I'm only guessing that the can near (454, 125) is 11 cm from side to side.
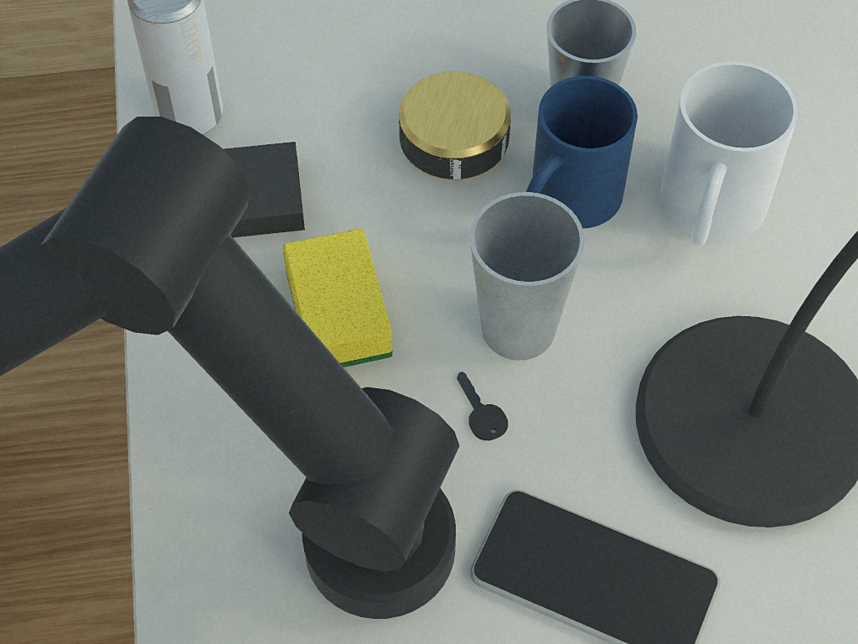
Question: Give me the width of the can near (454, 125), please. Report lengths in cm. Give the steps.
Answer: Depth ≈ 111.3 cm
Edge pixels: (399, 125), (509, 125)
Size in the image = 509 - 399 = 110 px
Focal length ≈ 1480 px
Real size = depth × size in the image / focal length = 111.3 × 110 / 1480 = 8.3 cm
